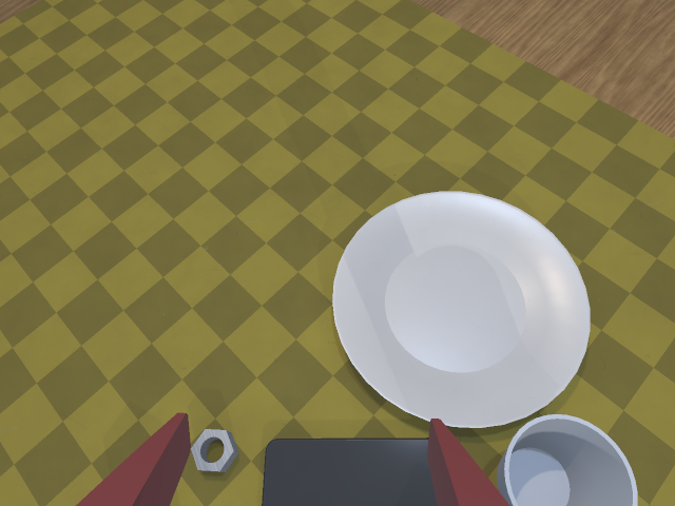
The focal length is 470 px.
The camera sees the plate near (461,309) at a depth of 44.8 cm.
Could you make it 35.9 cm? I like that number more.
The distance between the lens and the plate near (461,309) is 44.8 cm.
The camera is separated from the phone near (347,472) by 38.7 cm.
